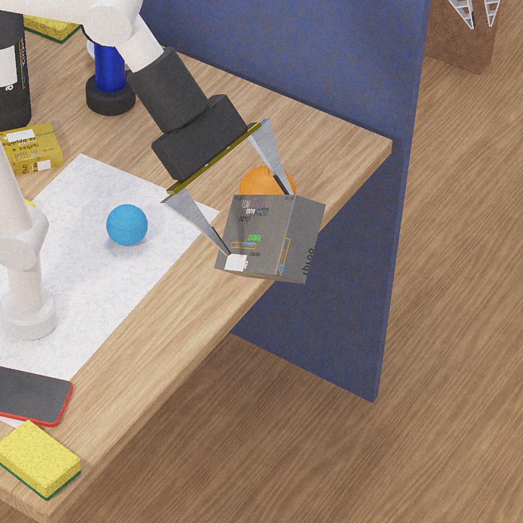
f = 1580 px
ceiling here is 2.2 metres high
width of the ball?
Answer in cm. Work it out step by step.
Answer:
Distance from the camera ≈ 211.4 cm
Edge pixels: (106, 225), (147, 225)
Size in pixels = 147 - 106 = 41 px
Actual size = distance from the camera · size in pixels / focal length = 211.4 · 41 / 1580 = 5.5 cm
